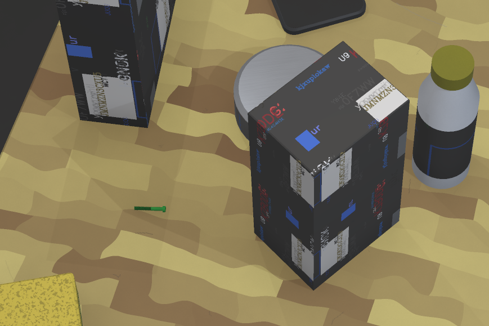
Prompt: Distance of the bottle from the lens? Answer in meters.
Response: Around 1.28 meters.

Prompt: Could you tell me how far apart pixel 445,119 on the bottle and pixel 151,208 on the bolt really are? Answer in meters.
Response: Just about 0.237 meters.

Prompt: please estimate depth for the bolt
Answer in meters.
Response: I'd estimate 1.355 meters.

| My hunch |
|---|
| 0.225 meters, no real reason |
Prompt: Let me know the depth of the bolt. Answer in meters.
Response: Estimated at 1.355 meters.

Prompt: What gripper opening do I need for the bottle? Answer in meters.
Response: 0.043 meters or so.

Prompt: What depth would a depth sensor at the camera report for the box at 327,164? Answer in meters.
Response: I'd estimate 1.181 meters.

